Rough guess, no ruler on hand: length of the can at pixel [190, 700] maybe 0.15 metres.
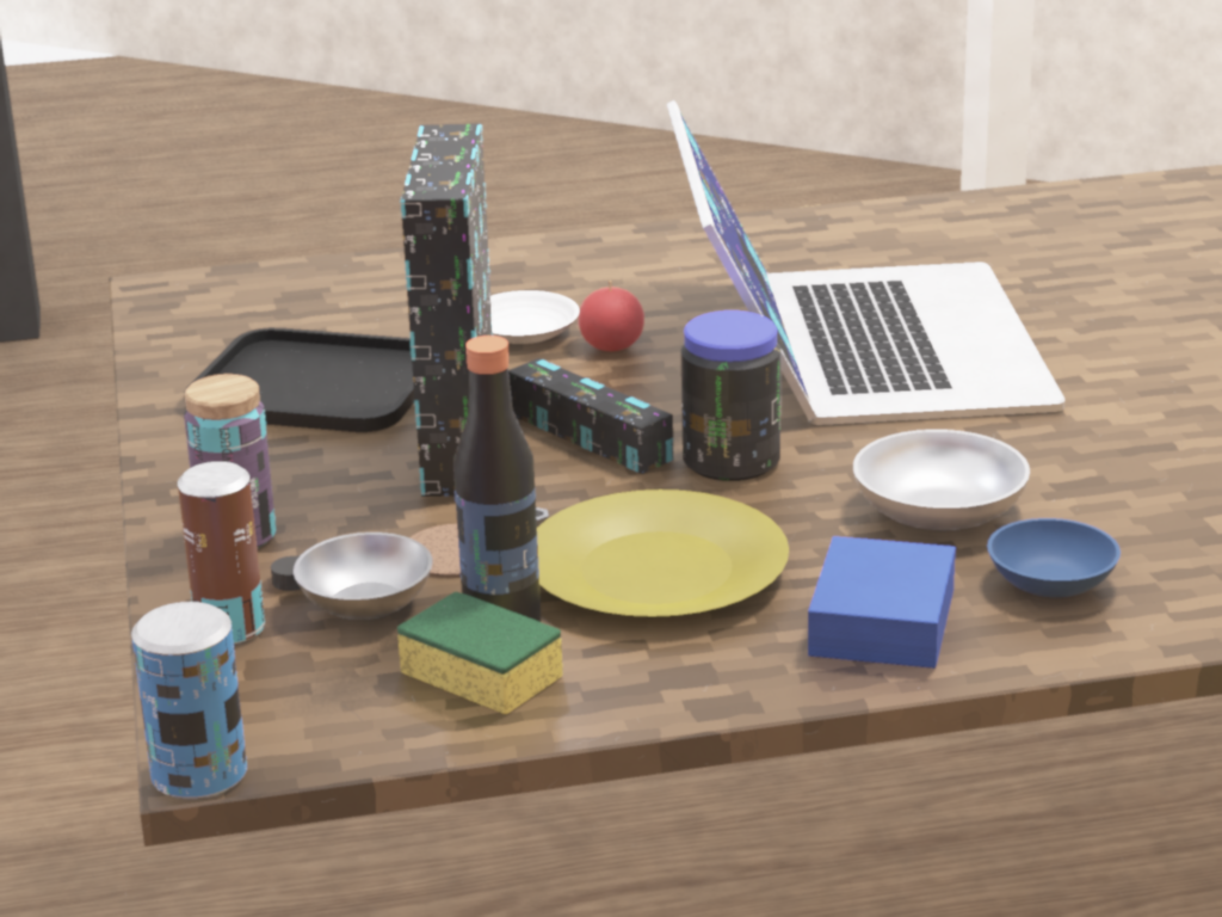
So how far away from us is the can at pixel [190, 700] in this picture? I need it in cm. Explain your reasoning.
Actual size ≈ 13.4 cm
Opposite edges: (178, 603), (202, 798)
Apparent size = √((202 − 178)² + (798 − 603)²) = 196 px
Focal length ≈ 2410 px
Depth = focal length × actual size ÷ apparent size = 2410 × 13.4 ÷ 196 = 164.8 cm
